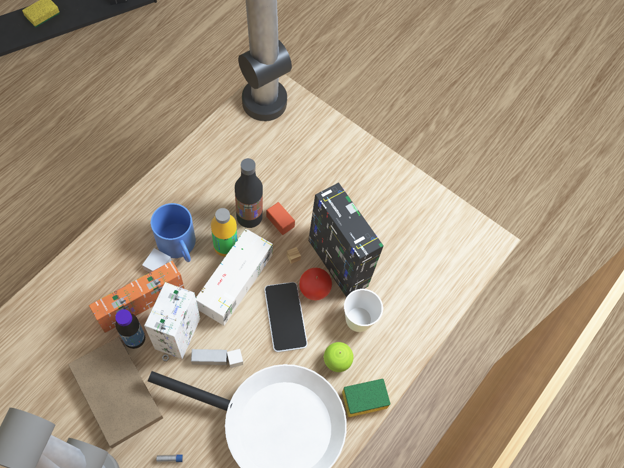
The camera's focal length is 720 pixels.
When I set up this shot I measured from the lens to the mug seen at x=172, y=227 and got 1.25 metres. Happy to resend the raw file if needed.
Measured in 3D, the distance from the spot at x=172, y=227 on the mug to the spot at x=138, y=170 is 0.72 metres.
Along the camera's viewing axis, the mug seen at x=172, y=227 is 1.25 metres out.
